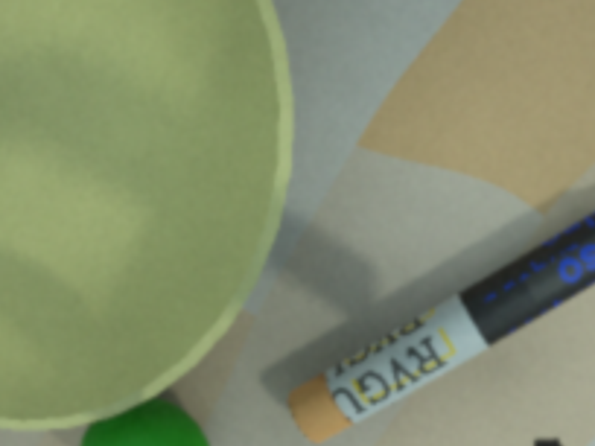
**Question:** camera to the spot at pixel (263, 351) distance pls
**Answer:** 21.2 centimeters

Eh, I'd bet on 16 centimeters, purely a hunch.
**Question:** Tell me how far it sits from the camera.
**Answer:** 21.2 centimeters

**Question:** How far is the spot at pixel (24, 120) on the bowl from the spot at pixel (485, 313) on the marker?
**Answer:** 13.8 centimeters

